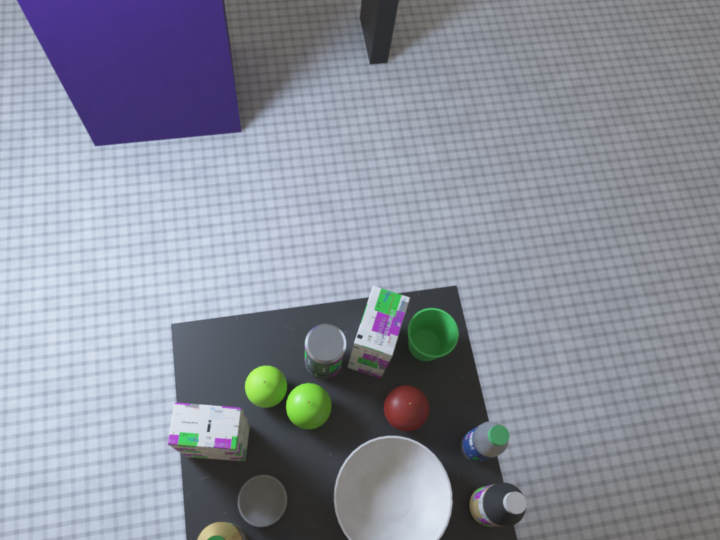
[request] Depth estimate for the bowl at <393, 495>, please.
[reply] It's roughly 107.1 cm from the lens.
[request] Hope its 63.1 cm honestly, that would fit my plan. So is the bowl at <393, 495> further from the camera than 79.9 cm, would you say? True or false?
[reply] True.
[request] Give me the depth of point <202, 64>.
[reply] That's 180.8 cm.
